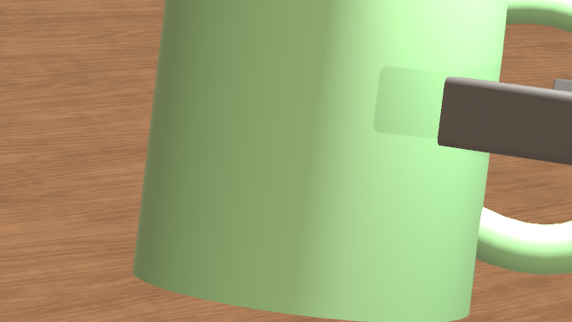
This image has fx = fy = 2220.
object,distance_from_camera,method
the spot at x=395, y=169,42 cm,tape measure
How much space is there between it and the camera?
42 cm

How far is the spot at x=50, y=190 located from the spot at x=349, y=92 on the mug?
247.3 cm

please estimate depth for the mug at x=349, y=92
41.6 cm

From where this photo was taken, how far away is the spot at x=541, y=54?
392.5 cm

